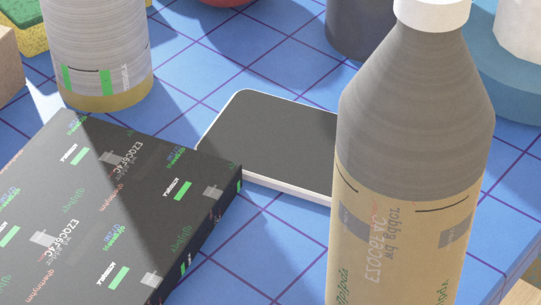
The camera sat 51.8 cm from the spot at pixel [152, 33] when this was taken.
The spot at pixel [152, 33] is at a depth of 51.8 cm.
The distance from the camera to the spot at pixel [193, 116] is 46.6 cm.
